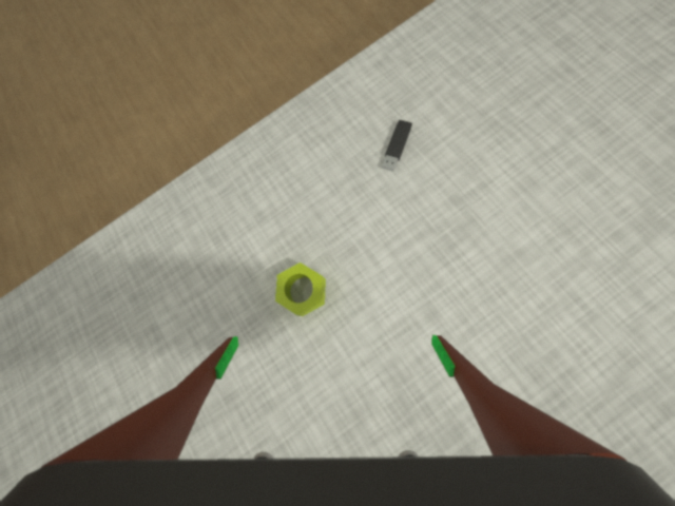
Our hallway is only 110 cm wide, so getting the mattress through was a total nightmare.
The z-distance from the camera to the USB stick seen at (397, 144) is 30 cm.
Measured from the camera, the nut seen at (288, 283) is 27.6 cm away.
